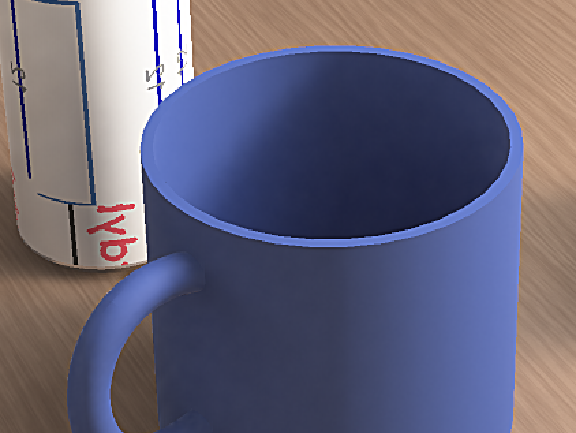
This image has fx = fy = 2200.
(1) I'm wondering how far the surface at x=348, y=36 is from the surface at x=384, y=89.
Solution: 17.4cm
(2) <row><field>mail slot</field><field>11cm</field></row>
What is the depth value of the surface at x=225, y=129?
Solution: 56.1cm
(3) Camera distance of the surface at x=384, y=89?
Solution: 56.3cm
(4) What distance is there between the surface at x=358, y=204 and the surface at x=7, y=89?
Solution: 10.2cm
